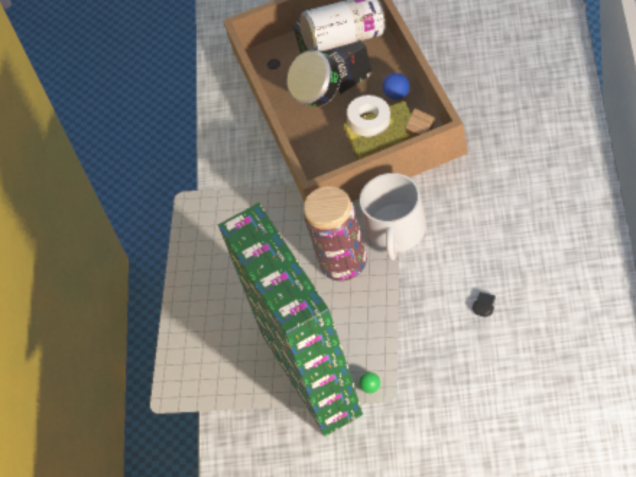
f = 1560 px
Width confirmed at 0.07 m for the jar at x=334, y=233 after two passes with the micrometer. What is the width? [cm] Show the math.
Actual size = 7.0 cm (given)
No estimate is needed, so the answer is 7.0 cm.
